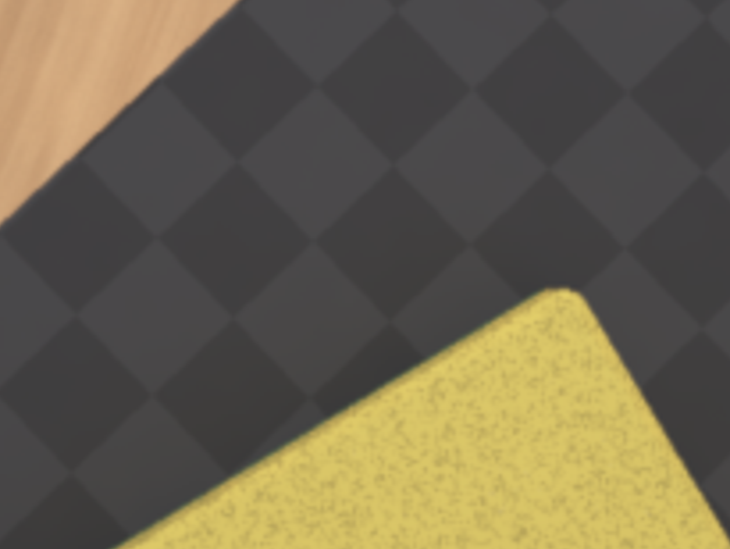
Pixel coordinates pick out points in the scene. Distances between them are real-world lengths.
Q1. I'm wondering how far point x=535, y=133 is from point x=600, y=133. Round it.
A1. 1 centimeter.

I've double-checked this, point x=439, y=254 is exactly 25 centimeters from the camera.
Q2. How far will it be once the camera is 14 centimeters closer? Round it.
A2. 11 centimeters.

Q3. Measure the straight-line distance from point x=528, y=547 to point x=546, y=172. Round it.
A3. 7 centimeters.

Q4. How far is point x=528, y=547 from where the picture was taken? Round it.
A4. 22 centimeters.

